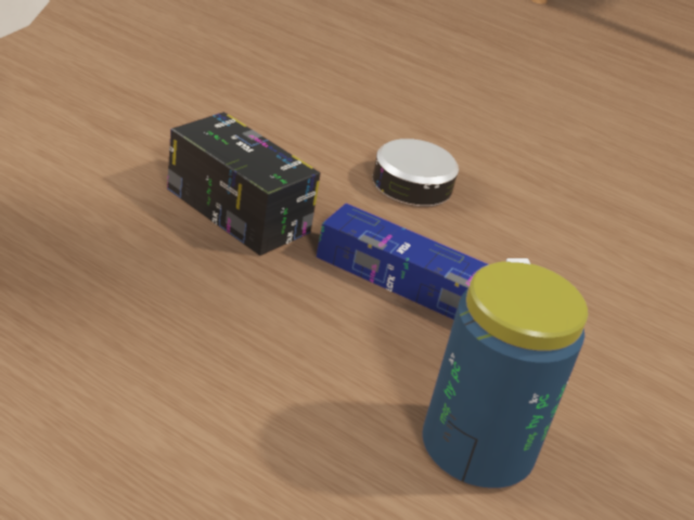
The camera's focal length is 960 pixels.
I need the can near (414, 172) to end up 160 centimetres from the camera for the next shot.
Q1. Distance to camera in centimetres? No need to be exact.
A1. 96 centimetres

